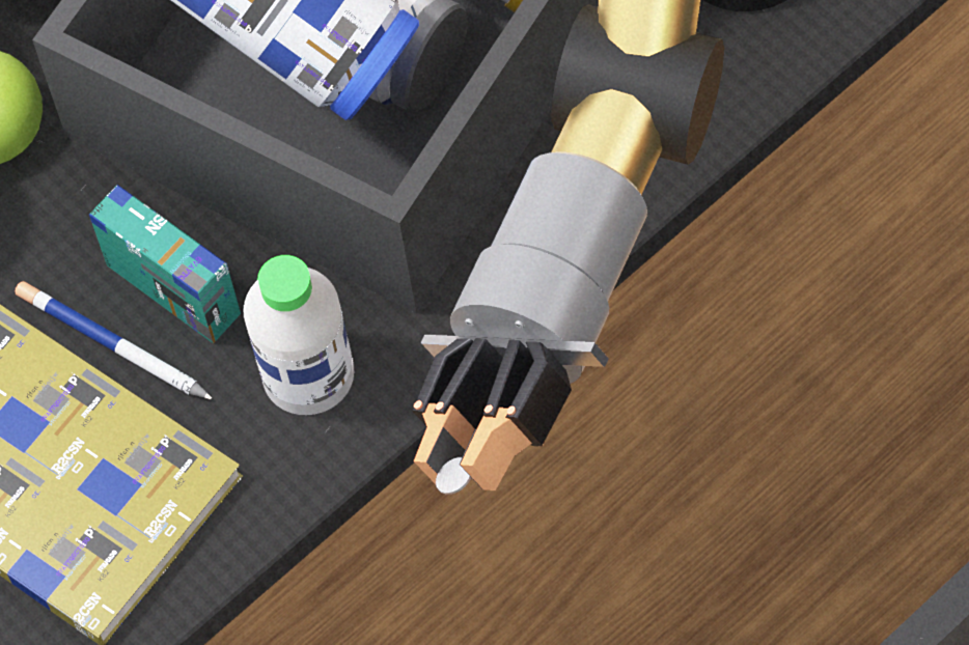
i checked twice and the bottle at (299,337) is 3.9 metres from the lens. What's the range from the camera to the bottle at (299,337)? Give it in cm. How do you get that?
Depth = 390.0 cm (your figure)
Answer: 390.0 cm
